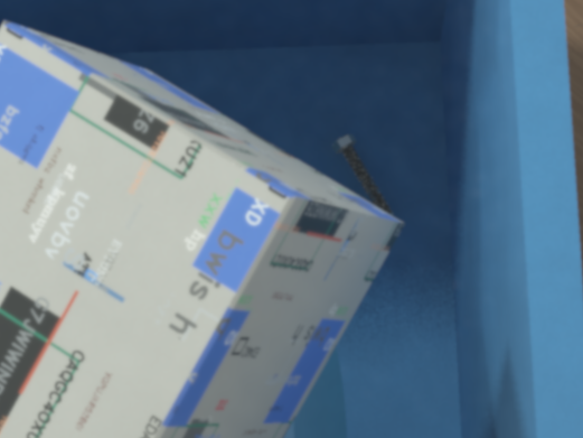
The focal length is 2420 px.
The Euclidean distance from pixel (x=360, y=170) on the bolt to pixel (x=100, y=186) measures 0.267 metres.
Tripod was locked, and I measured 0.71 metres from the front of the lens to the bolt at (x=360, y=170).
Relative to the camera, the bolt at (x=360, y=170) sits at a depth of 0.71 metres.
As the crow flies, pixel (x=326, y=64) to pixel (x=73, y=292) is 0.284 metres.
